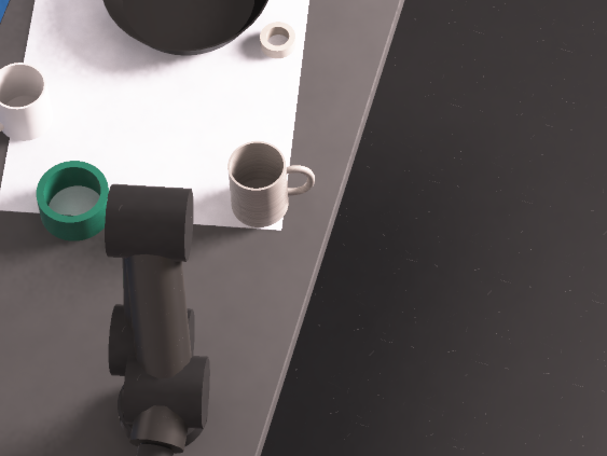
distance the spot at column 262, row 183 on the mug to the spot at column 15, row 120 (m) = 0.34
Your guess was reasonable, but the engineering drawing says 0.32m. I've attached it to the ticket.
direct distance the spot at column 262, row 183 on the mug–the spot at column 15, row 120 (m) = 0.32
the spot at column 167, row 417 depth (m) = 2.92
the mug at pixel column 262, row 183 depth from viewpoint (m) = 3.3
